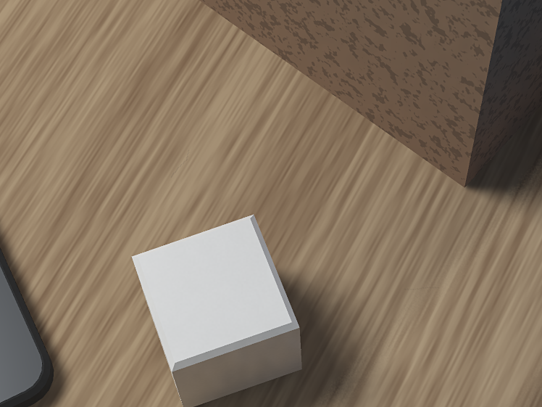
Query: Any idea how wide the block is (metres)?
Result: 0.034m
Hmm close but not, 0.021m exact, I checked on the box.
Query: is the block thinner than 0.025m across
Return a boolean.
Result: true
